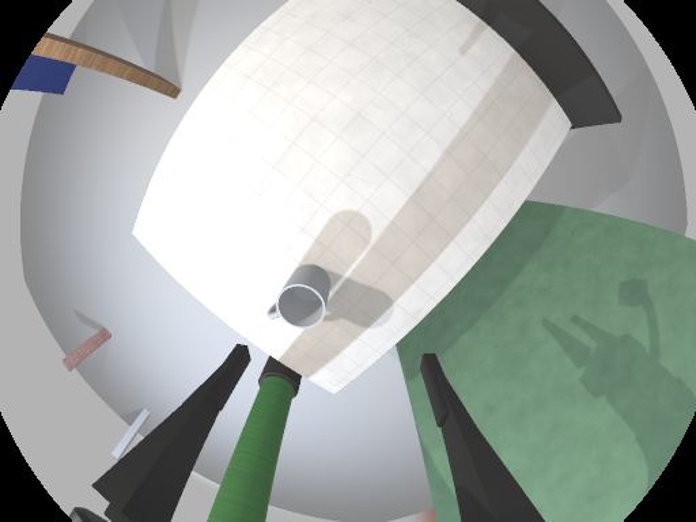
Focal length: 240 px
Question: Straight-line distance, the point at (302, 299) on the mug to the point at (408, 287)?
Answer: 18 centimeters

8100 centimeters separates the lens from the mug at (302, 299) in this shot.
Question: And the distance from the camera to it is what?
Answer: I think there's been a mix-up: it looks like 39 centimeters, not 8100 centimeters.

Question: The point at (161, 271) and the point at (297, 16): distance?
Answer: 143.8 centimeters

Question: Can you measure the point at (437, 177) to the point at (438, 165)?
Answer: 2 centimeters

